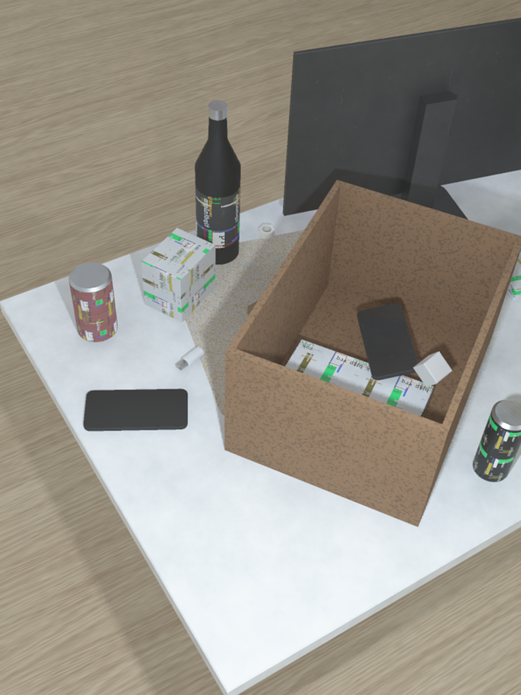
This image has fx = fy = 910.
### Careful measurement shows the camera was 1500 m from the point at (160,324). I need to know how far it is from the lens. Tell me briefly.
I think there's been a mix-up: it looks like 1506 mm, not 1500 m.

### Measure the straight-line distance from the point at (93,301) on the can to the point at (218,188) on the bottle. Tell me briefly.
Estimated: 278 mm.

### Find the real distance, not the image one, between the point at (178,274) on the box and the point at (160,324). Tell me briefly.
Looks like 106 mm.

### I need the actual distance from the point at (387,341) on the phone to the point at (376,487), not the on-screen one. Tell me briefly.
It's about 241 mm.

